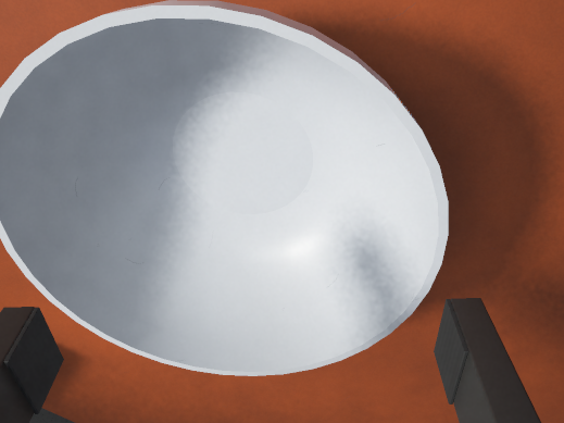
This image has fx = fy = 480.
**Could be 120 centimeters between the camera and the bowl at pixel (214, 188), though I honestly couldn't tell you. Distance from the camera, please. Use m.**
0.213 m.

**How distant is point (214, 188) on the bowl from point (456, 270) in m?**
0.124 m.

